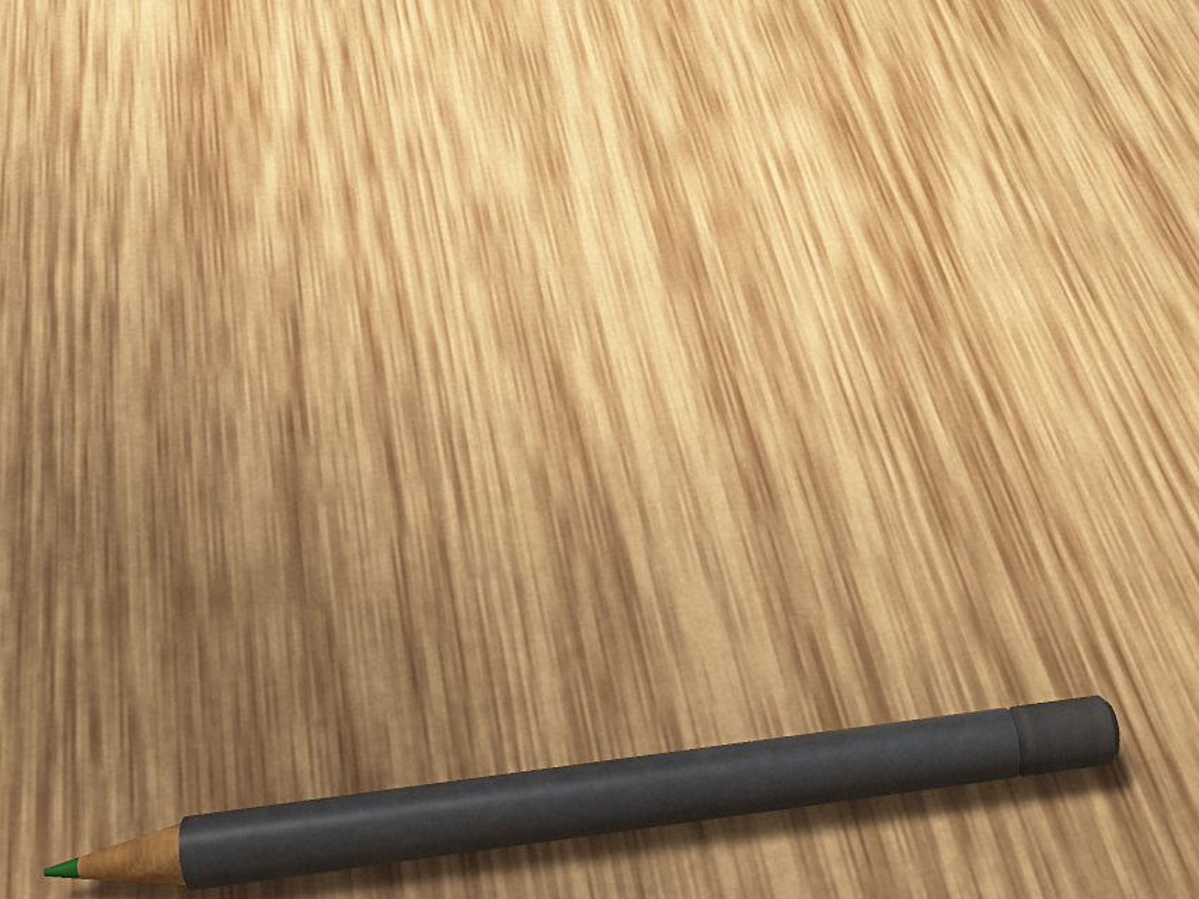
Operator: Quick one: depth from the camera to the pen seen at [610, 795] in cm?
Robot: Depth: 18.1 cm.
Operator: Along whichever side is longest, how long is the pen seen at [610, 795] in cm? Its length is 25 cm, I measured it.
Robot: Based on your figure, 25 cm.
